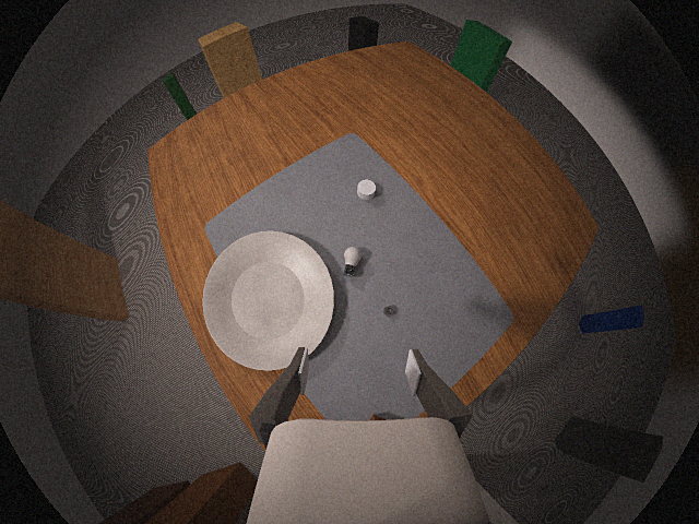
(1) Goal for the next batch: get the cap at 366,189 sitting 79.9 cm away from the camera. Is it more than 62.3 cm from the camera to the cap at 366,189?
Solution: nope
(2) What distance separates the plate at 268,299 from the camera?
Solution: 38.2 cm
